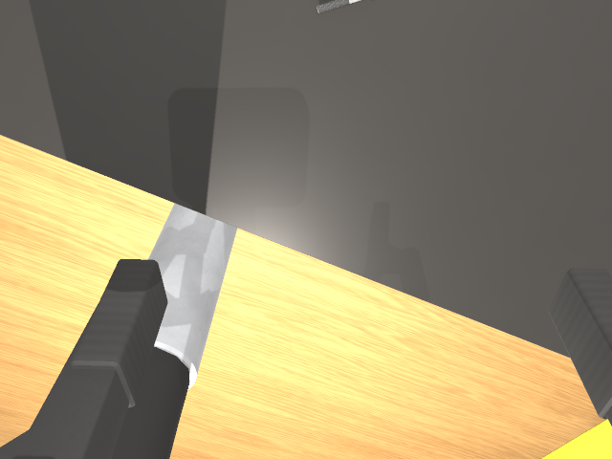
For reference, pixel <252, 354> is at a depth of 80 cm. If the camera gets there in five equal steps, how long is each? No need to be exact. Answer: 16 cm
